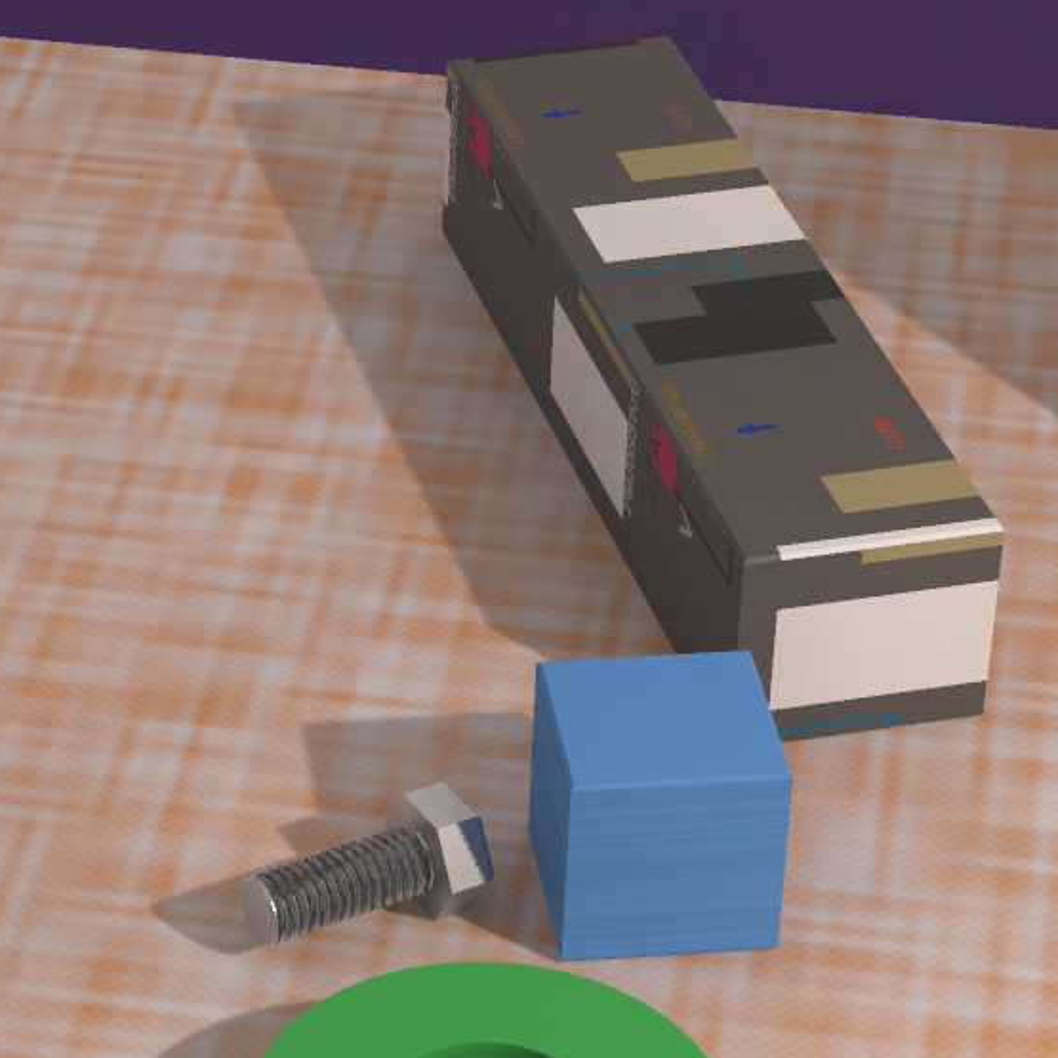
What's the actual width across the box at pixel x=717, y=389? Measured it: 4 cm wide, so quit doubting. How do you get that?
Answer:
Physical size ≈ 4.0 cm (from the question)
No estimate is needed, so the answer is 4.0 cm.
